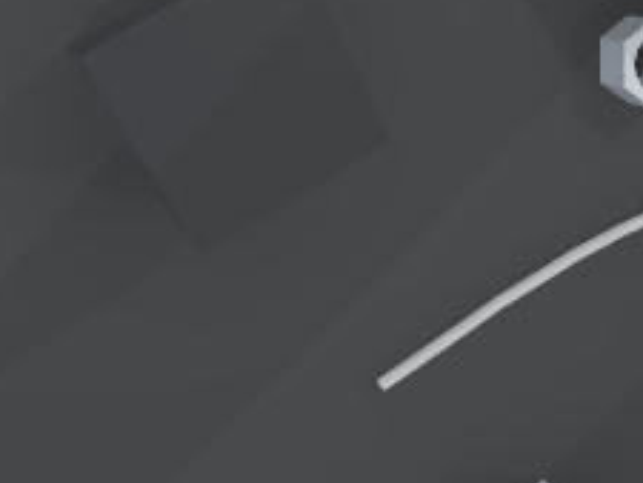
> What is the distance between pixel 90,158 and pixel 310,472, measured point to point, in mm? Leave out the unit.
96
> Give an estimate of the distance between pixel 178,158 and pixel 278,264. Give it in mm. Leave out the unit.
58
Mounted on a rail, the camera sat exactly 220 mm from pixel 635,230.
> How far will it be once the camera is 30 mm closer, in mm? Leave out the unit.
190
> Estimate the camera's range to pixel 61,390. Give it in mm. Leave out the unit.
181
